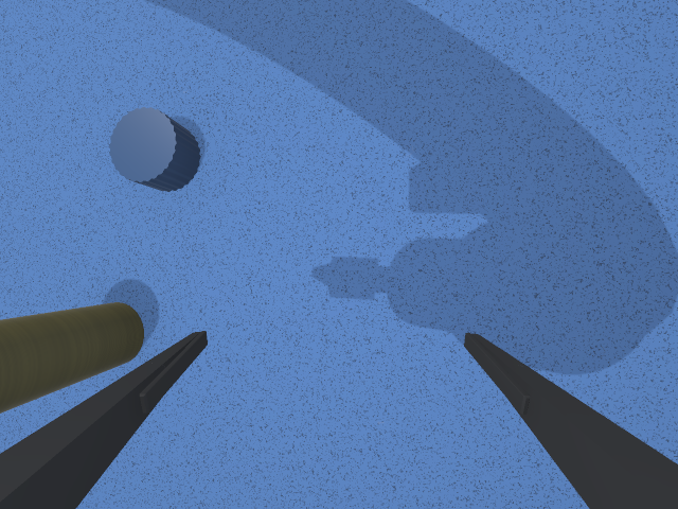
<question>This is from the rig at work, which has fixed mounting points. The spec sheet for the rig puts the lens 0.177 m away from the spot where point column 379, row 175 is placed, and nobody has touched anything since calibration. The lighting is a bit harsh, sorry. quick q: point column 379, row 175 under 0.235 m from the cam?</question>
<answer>yes</answer>
